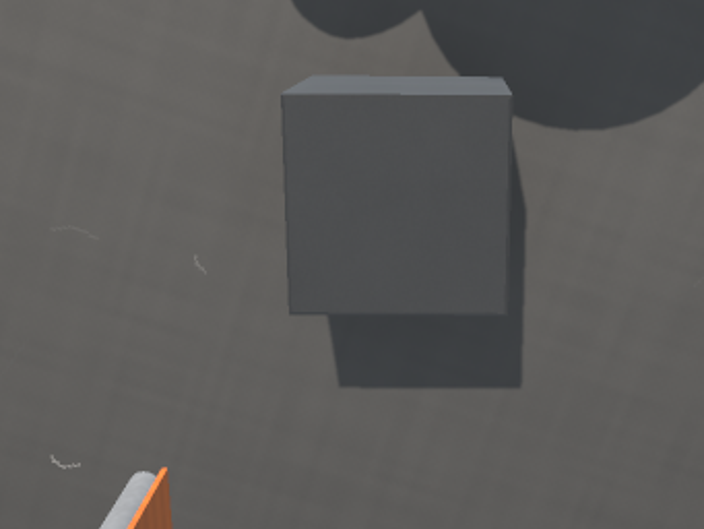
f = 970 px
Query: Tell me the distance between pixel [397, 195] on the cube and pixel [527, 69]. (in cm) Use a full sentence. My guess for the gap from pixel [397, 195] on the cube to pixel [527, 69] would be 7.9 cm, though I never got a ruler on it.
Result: Between pixel [397, 195] on the cube and pixel [527, 69], the distance is 6.7 cm.
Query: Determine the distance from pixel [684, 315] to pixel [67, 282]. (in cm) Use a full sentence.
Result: The direct distance between pixel [684, 315] and pixel [67, 282] works out to 18.1 cm.
